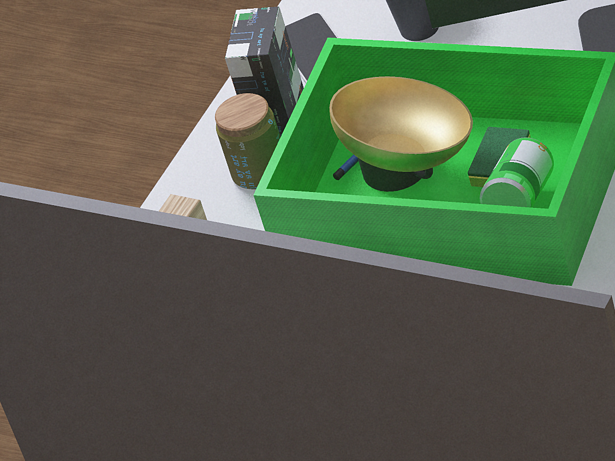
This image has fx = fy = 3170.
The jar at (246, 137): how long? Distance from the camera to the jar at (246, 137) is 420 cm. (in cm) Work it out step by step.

Distance from the camera = 420.0 cm (from the question)
Edges: (236, 95), (262, 176)
Apparent size = √((262 - 236)² + (176 - 95)²) = 85 px
True size = distance from the camera × apparent size / focal length = 420.0 × 85 / 3170 = 11.3 cm
